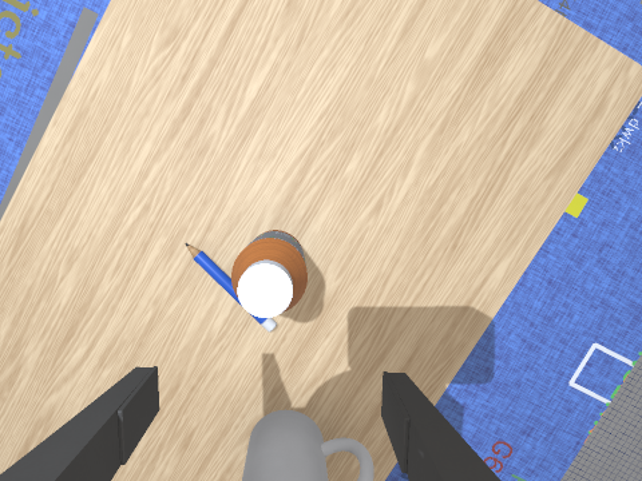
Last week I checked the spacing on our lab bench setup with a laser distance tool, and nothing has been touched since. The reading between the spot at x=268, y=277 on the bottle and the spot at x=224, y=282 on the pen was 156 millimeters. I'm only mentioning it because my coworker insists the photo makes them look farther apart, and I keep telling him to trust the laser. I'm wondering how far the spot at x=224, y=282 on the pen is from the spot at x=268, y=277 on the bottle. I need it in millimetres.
The answer is 156 millimeters.
